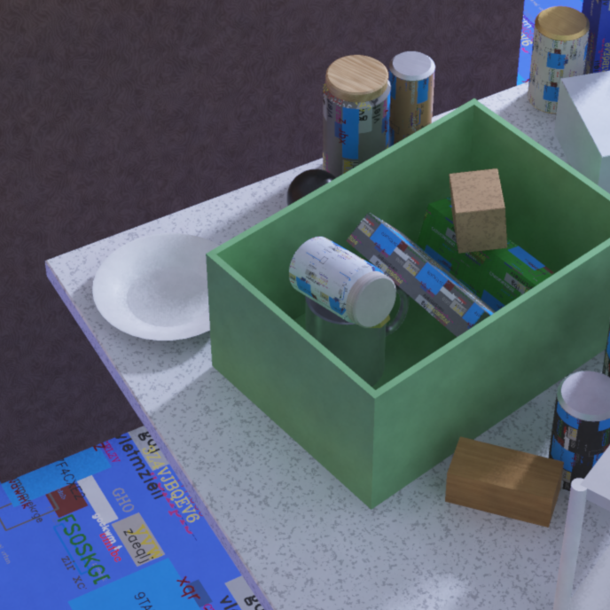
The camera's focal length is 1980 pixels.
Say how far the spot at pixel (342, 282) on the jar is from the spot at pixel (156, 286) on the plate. ~32 cm
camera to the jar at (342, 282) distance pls ~198 cm
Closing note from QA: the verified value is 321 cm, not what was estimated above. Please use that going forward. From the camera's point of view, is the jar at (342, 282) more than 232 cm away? yes
